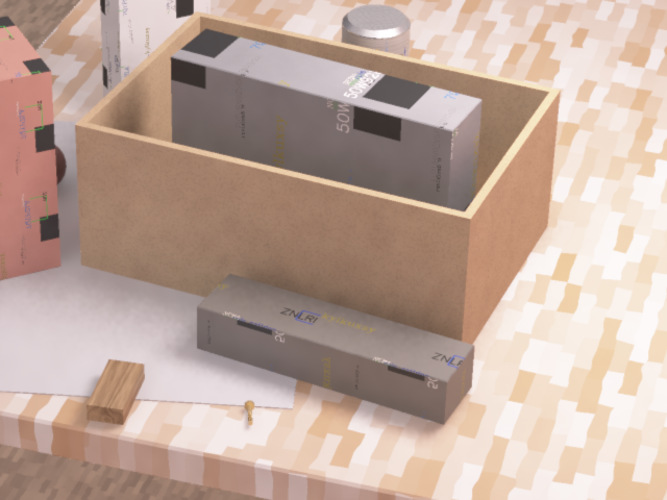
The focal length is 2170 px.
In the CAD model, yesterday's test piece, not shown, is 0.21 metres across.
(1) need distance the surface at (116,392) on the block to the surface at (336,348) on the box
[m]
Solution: 0.15 metres.
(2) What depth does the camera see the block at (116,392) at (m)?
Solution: 1.46 metres.
